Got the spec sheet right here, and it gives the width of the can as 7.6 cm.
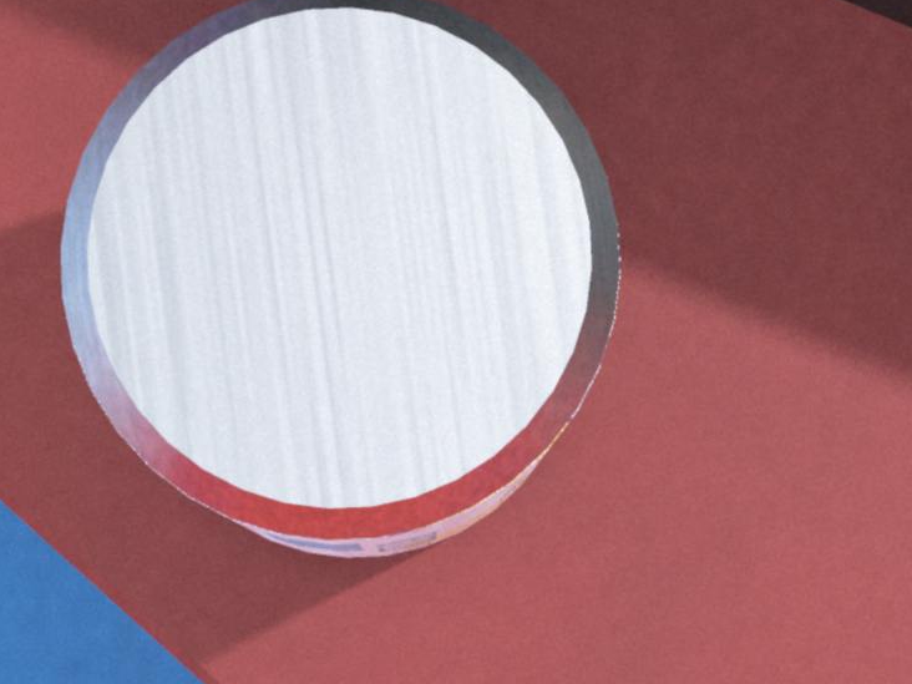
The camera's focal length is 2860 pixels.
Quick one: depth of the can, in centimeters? 38.7
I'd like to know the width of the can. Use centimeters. 7.6
